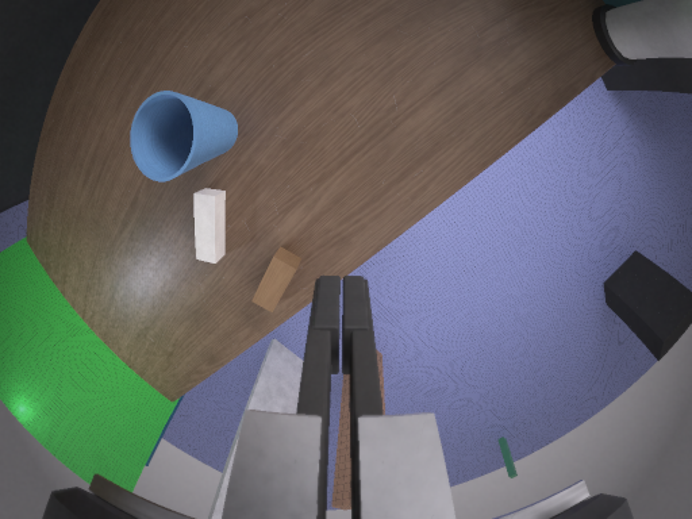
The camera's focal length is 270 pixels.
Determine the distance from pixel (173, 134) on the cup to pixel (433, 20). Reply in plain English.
roughly 286 mm
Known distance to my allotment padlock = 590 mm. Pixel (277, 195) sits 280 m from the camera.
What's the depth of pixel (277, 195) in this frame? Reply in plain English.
Roughly 283 mm. The 280 m figure must have the wrong number or unit.
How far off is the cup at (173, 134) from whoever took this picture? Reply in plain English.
I'd say 213 mm.
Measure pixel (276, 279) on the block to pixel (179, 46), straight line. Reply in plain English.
Around 308 mm, point to point.
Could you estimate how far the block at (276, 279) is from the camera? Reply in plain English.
Maybe 297 mm.
